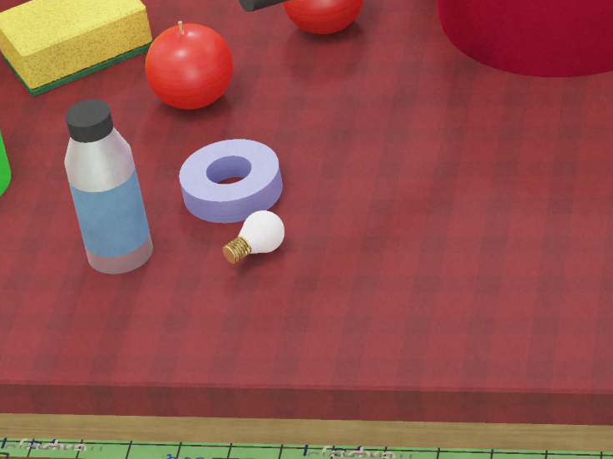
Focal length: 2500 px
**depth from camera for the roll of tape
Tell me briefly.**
1.7 metres or so.

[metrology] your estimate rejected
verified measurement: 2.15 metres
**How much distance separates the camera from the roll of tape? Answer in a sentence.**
It's 2.15 metres away.

